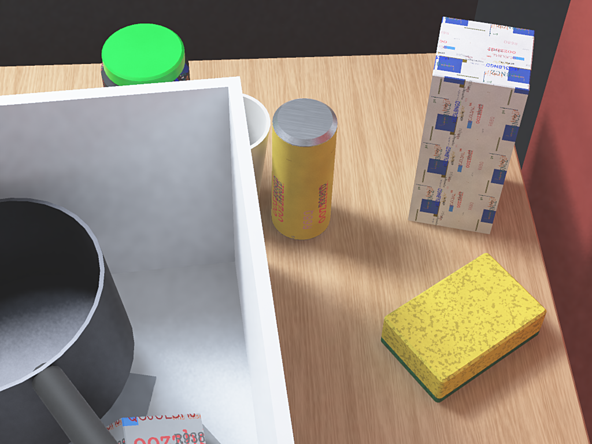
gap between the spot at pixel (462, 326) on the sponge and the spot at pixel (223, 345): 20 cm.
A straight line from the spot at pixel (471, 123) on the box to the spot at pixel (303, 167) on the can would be 14 cm long.
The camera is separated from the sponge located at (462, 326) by 89 cm.
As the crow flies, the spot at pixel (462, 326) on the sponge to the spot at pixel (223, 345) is 20 cm.
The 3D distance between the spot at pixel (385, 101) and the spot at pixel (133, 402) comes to 41 cm.
